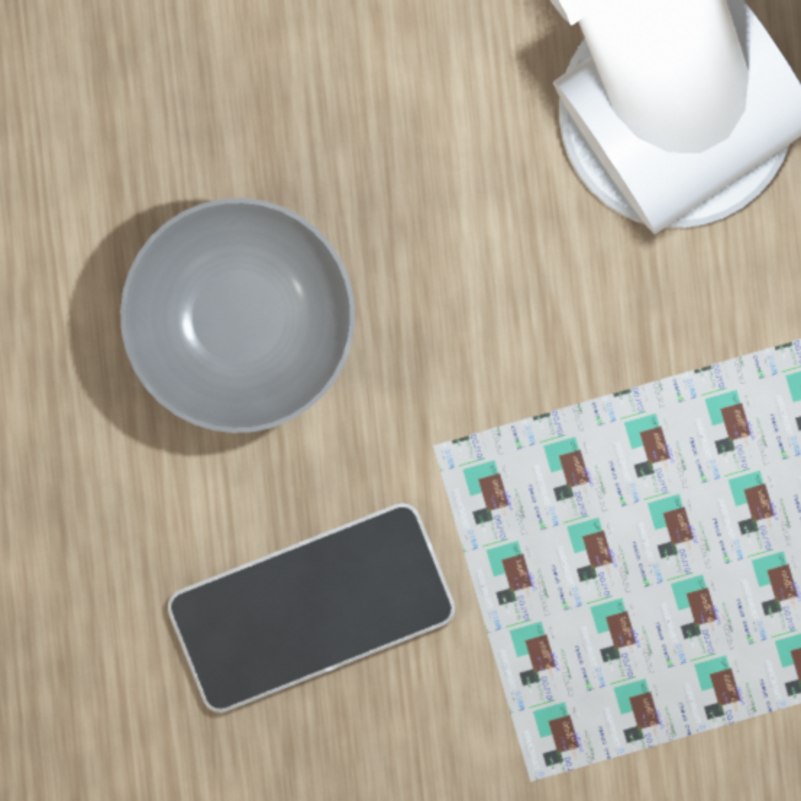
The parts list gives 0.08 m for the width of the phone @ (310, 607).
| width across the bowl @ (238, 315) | 0.15 m |
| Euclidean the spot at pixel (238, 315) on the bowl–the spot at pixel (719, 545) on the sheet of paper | 0.34 m |
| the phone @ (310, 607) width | 0.08 m |
